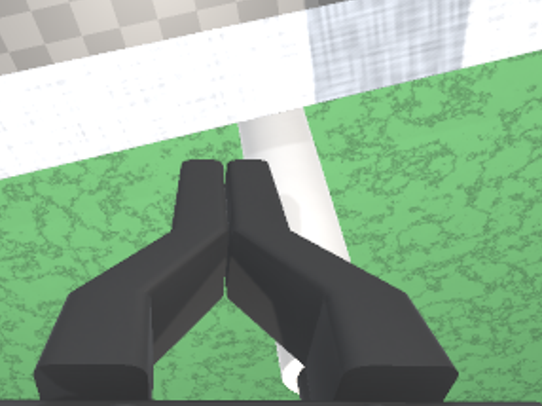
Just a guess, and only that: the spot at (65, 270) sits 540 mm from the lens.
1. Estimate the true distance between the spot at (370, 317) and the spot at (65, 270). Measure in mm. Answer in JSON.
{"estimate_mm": 1861}
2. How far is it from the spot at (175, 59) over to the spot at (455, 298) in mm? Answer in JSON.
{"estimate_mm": 2023}
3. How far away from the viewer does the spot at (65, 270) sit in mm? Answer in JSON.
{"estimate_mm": 1832}
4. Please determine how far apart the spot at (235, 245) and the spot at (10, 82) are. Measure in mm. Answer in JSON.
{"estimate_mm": 271}
